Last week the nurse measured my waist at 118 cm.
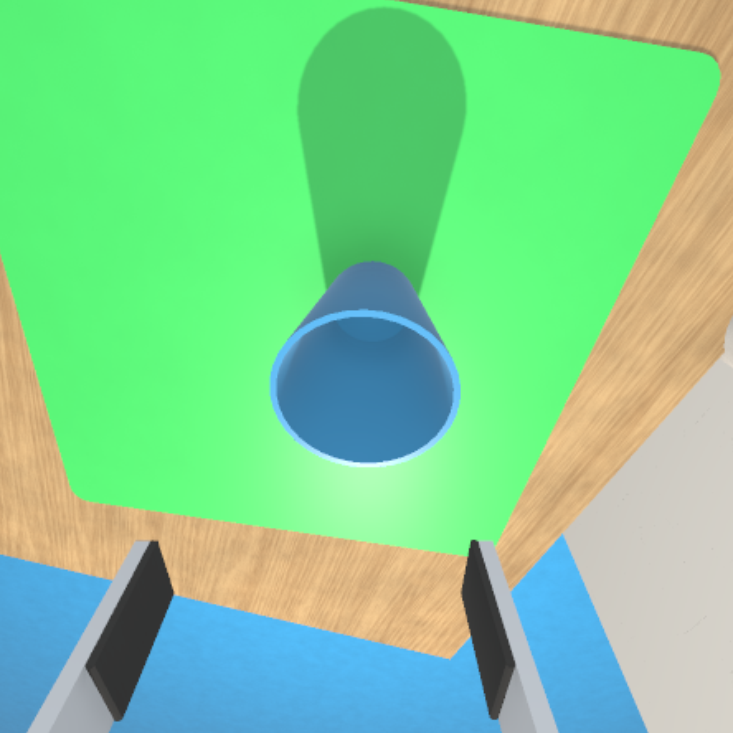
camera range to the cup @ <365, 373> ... 25 cm.
